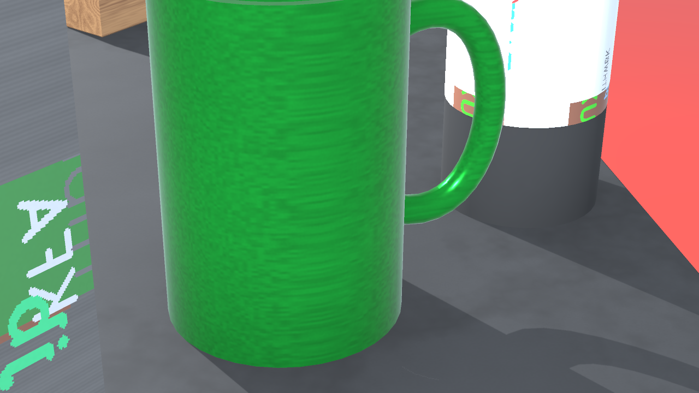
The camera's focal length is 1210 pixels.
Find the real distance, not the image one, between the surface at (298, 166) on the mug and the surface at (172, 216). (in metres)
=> 0.049 m
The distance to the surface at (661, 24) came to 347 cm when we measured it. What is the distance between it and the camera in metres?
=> 3.47 m
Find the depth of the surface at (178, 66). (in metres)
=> 0.331 m
